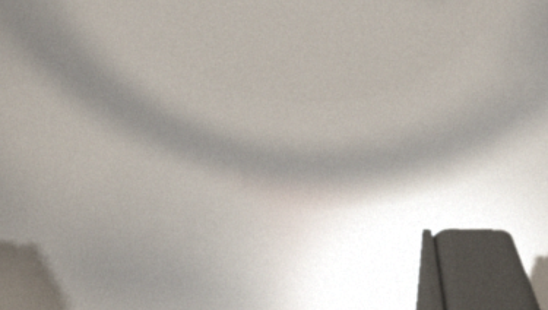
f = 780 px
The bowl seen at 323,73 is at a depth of 14.3 cm.
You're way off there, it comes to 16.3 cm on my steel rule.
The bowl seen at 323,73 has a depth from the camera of 16.3 cm.
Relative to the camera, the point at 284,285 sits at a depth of 17.4 cm.
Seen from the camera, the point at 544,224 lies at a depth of 15.6 cm.
